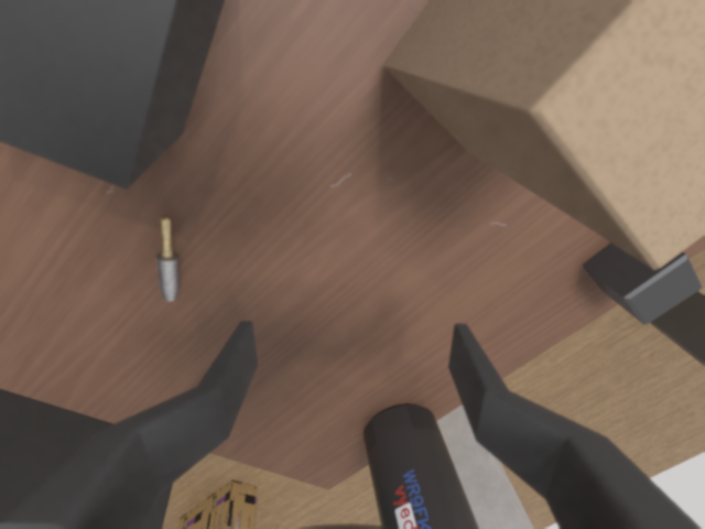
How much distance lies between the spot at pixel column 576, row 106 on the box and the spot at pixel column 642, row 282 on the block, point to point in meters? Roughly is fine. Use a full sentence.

From the spot at pixel column 576, row 106 on the box to the spot at pixel column 642, row 282 on the block it is 0.16 m.

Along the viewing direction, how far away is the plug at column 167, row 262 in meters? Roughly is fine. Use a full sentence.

In camera coordinates, the plug at column 167, row 262 has a depth of 0.14 m.

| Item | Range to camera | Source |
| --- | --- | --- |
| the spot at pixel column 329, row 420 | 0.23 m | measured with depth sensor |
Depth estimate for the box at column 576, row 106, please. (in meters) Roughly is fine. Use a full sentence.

The distance from the camera to the box at column 576, row 106 is 0.05 m.

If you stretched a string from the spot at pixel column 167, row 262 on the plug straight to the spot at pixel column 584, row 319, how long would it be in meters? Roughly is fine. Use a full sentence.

The 3D distance between the spot at pixel column 167, row 262 on the plug and the spot at pixel column 584, row 319 comes to 0.23 m.

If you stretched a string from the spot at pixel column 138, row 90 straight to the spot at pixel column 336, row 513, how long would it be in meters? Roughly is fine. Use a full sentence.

As the crow flies, the spot at pixel column 138, row 90 to the spot at pixel column 336, row 513 is 2.89 m.

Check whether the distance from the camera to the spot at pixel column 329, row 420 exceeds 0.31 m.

Nope

